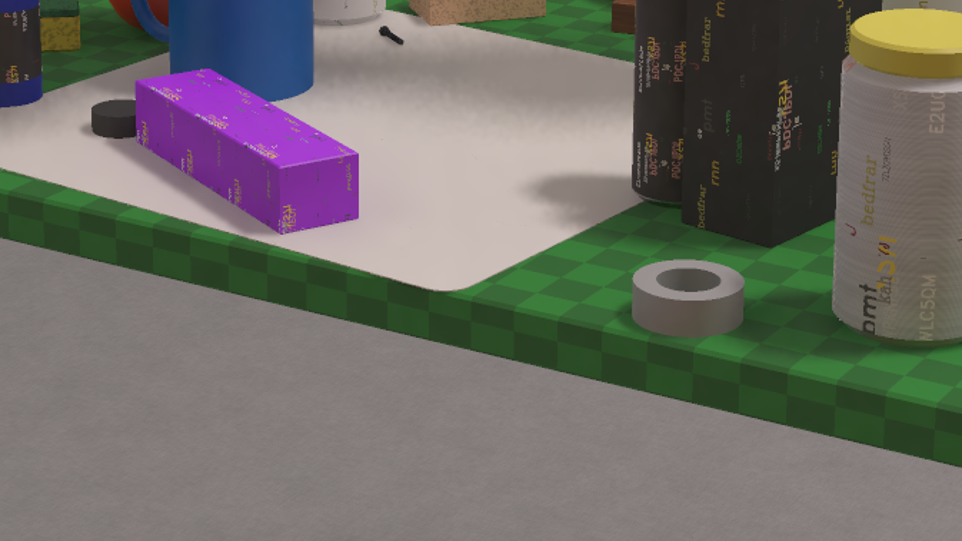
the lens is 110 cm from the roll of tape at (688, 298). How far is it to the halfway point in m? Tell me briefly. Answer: It works out to 0.55 metres.
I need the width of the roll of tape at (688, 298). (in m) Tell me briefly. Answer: The roll of tape at (688, 298) measures 0.04 metres across.
